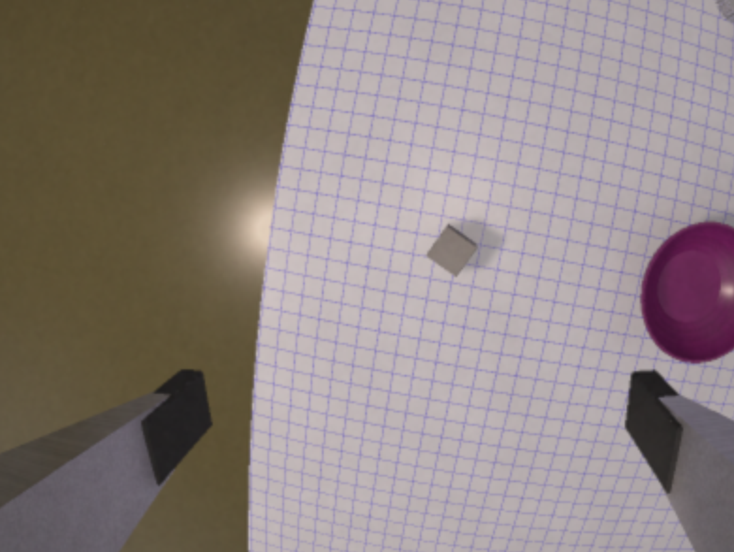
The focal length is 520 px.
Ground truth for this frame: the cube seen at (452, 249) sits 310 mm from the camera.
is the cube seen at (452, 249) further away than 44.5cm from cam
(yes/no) no
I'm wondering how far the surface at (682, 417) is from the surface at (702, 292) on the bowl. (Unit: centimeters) 30.1cm
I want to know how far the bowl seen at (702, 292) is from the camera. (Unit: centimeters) 30.4cm
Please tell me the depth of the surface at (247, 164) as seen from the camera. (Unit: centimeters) 84cm
